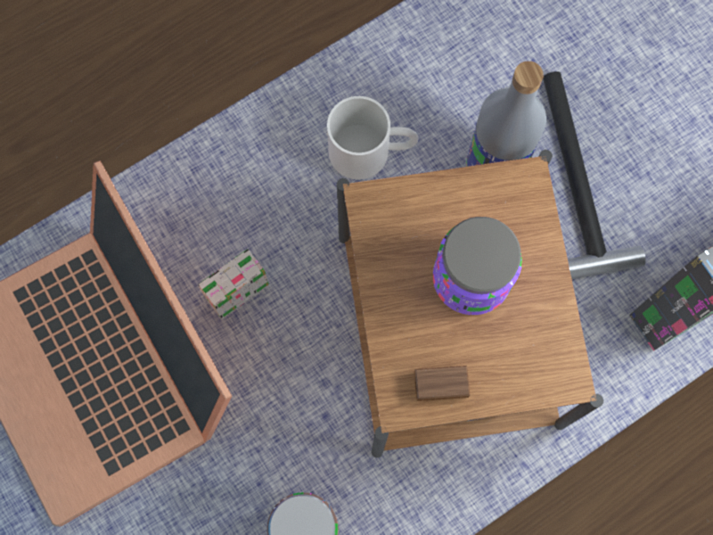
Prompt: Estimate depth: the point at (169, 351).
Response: Along the camera's viewing axis, the point at (169, 351) is 50.3 inches out.

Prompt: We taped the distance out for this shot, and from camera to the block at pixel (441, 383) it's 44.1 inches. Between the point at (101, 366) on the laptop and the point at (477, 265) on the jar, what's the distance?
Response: Taking depth into account, the point at (101, 366) on the laptop and the point at (477, 265) on the jar are 20.6 inches apart.

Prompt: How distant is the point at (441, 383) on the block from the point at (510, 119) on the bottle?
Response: In the real scene, the point at (510, 119) on the bottle and the point at (441, 383) on the block are separated by 11.9 inches, point to point.

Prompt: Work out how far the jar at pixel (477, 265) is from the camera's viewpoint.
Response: The jar at pixel (477, 265) has a depth from the camera of 42.1 inches.

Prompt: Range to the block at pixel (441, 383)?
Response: The block at pixel (441, 383) sits 44.1 inches from the camera.

